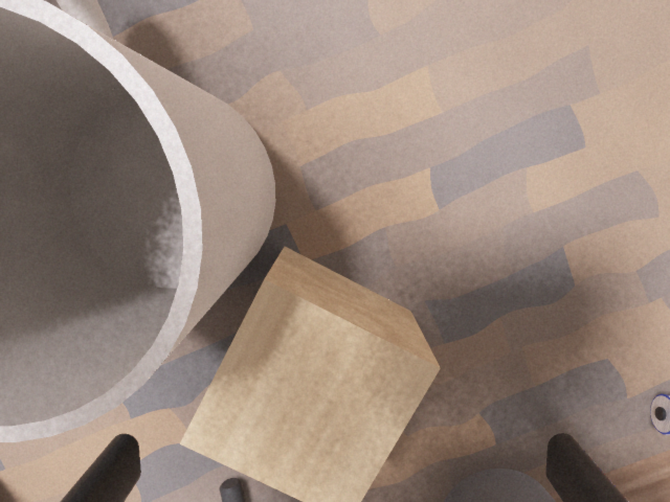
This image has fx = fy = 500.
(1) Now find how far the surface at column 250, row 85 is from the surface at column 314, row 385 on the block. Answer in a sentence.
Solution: The Euclidean distance from the surface at column 314, row 385 on the block to the surface at column 250, row 85 measures 102 millimeters.
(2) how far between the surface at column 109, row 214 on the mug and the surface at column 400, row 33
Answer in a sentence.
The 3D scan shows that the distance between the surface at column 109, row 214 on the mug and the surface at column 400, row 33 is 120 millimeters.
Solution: From the surface at column 109, row 214 on the mug to the surface at column 400, row 33 it is 120 millimeters.
